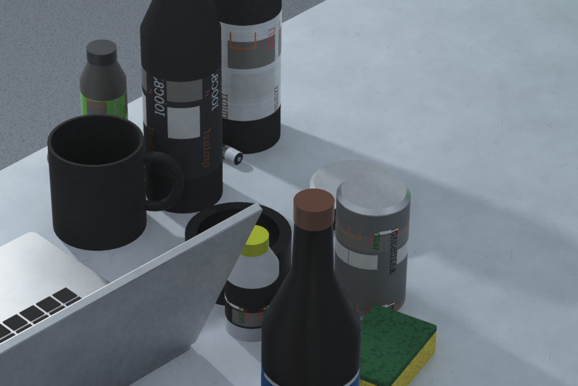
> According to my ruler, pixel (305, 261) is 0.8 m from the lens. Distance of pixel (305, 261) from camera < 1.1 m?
Yes.
